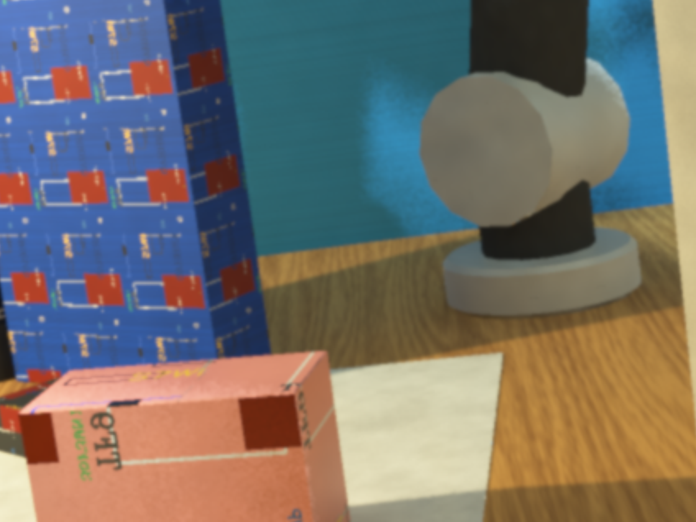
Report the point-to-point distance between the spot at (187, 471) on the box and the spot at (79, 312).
401 mm
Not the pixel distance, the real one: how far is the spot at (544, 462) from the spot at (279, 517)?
180 mm
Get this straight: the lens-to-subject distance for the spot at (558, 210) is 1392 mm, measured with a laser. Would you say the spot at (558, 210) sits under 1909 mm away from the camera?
yep
